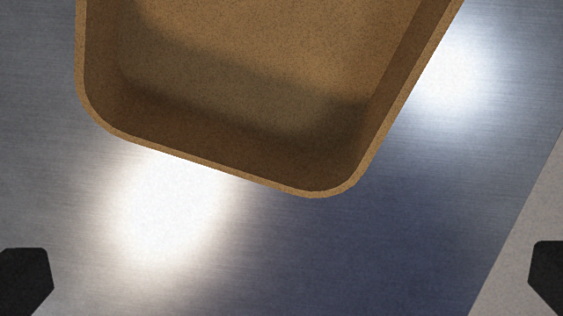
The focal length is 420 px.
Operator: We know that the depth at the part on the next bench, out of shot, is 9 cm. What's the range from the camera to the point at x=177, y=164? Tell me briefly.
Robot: About 33.2 cm.
